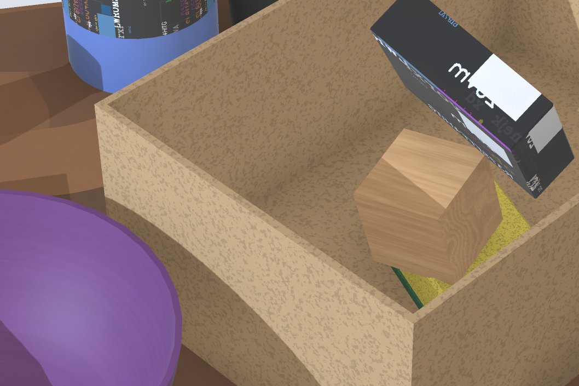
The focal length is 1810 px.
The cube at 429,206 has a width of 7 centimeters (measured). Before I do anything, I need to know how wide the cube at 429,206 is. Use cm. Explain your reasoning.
True size = 7.0 cm (as stated)
No estimate is needed, so the answer is 7.0 cm.
